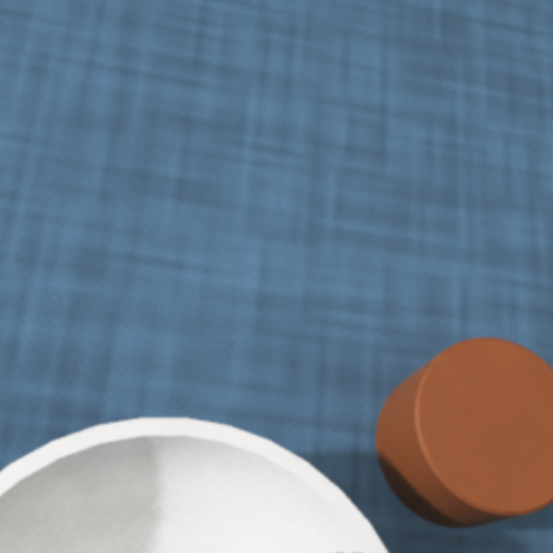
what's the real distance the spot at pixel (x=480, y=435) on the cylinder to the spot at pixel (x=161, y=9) 5.2 inches
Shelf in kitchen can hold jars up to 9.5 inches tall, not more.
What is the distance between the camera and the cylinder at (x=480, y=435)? 6.4 inches
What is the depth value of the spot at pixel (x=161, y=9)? 8.5 inches
